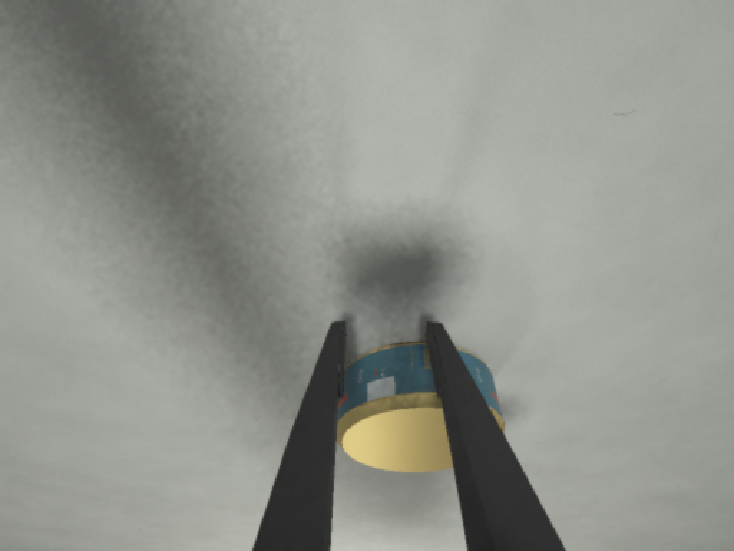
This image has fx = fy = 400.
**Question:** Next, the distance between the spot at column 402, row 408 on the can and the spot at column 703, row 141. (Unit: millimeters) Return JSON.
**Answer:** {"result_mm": 142}

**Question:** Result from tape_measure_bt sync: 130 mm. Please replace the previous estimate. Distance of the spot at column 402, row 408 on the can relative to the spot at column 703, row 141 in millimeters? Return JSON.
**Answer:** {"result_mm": 130}

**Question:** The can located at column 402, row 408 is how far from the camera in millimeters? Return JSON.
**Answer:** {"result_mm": 160}

